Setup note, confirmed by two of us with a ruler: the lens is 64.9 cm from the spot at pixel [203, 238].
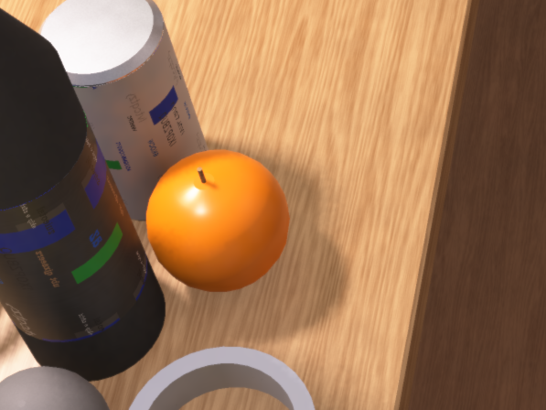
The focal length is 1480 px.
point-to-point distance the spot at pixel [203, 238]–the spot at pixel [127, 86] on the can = 7.4 cm
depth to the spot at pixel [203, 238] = 64.9 cm
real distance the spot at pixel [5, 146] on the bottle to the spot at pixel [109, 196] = 7.6 cm
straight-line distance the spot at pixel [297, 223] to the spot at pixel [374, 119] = 7.1 cm
